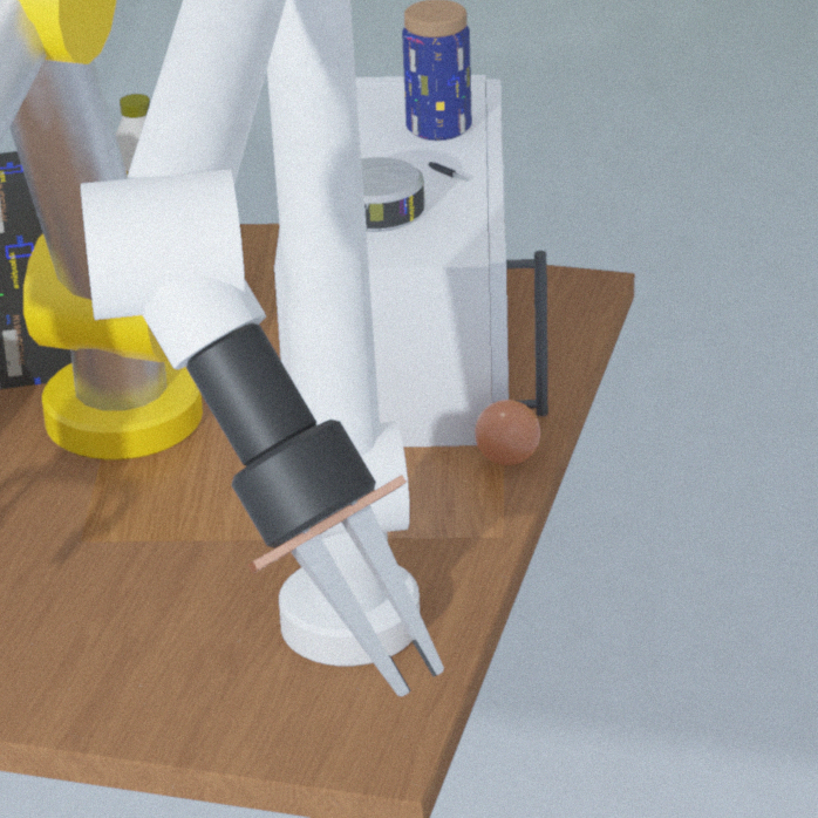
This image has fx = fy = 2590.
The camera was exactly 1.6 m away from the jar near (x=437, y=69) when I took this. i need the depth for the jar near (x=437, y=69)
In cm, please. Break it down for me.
Depth = 160.0 cm (as stated)
Answer: 160.0 cm
